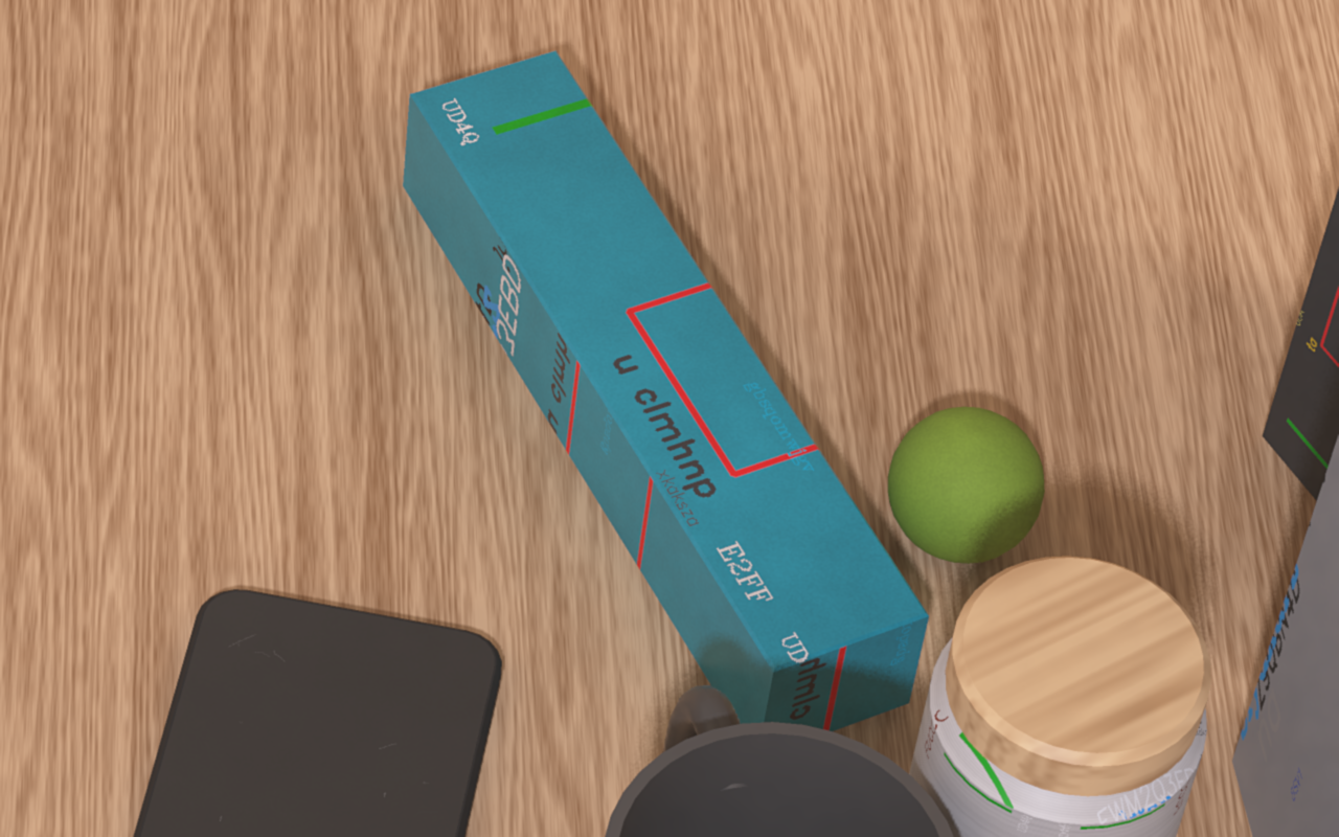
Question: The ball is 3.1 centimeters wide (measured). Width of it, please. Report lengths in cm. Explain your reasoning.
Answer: Real size = 3.1 cm (as stated)
Answer: 3.1 cm
